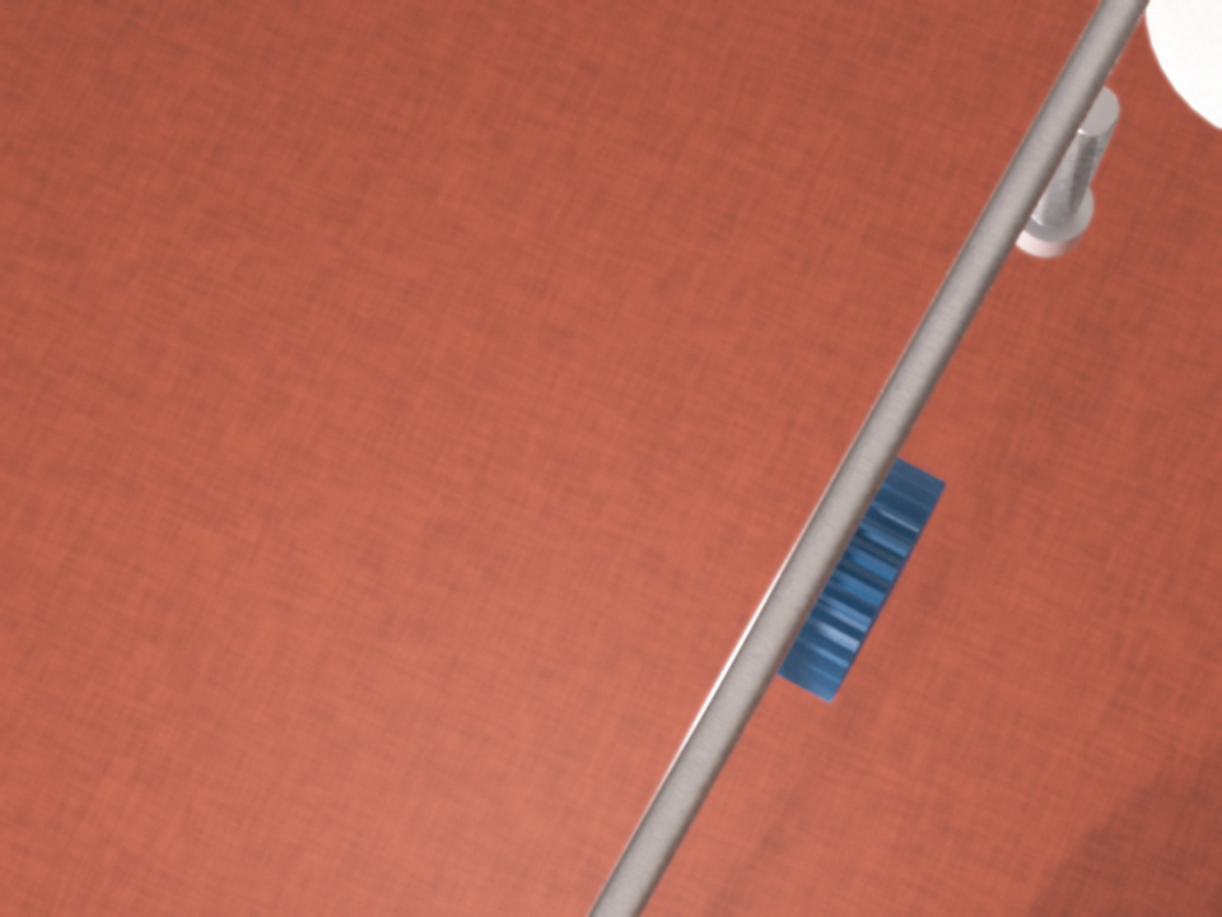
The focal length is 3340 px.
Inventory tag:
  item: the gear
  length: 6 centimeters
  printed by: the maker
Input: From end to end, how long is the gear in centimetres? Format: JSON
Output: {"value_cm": 6}
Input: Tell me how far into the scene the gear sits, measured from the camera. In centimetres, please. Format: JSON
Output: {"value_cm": 79}
